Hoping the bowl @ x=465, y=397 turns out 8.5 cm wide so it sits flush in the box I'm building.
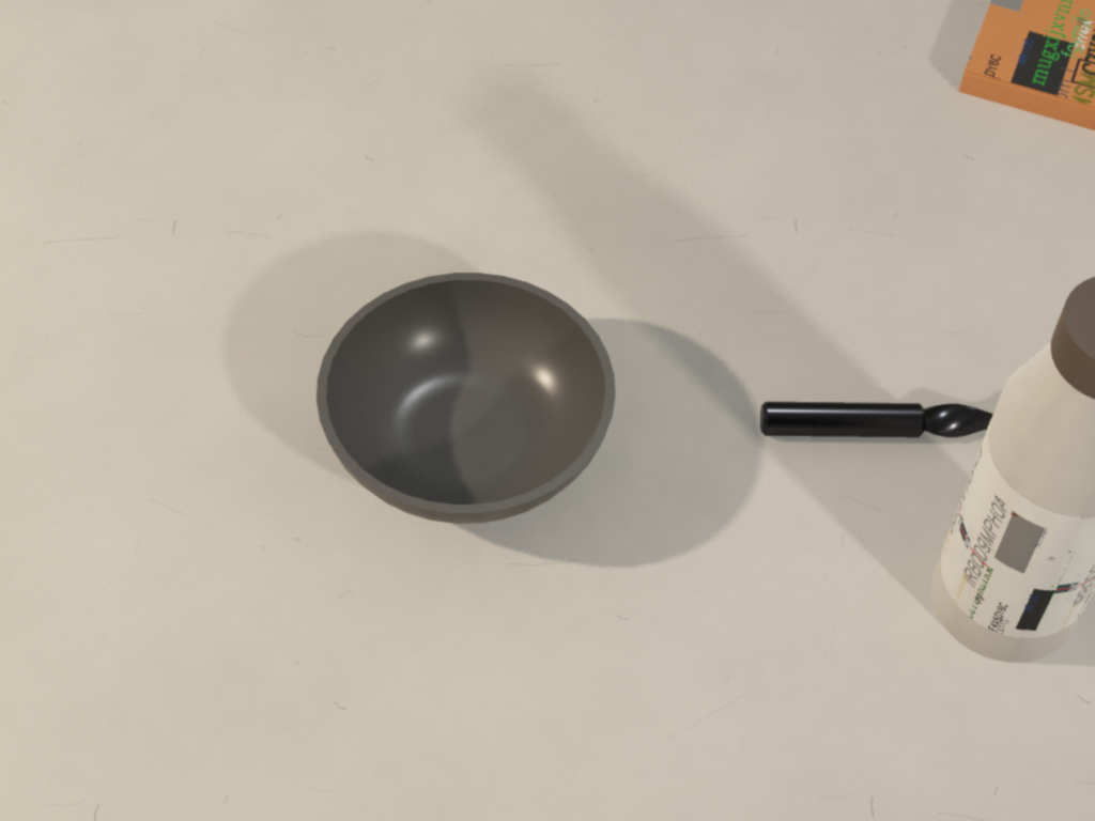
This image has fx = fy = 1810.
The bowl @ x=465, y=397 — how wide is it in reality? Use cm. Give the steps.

Distance ≈ 54.1 cm
Opposite edges: (317, 398), (614, 398)
Span in the image = 614 - 317 = 297 px
Physical span = distance · span in the image / focal length = 54.1 · 297 / 1810 = 8.9 cm
